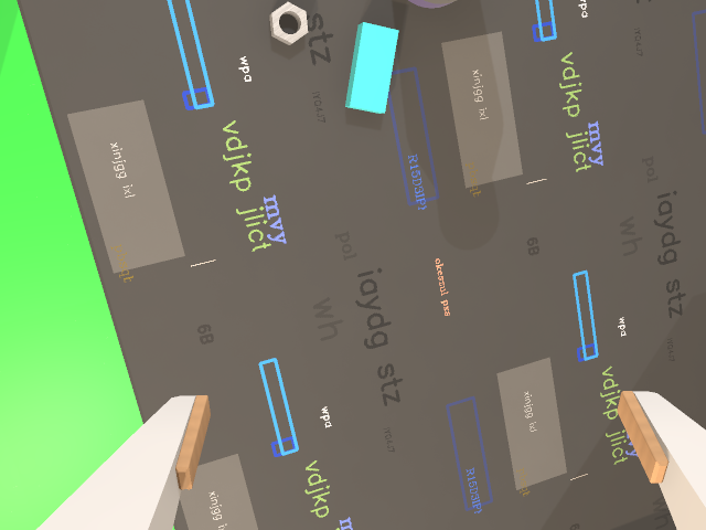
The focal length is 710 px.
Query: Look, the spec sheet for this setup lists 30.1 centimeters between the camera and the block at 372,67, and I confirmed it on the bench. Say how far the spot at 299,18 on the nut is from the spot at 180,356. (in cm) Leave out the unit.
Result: 15.2
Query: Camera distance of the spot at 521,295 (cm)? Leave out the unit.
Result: 34.7
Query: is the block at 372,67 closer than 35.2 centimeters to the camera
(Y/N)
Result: Y
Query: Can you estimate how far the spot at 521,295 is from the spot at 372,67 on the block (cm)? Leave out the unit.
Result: 13.1
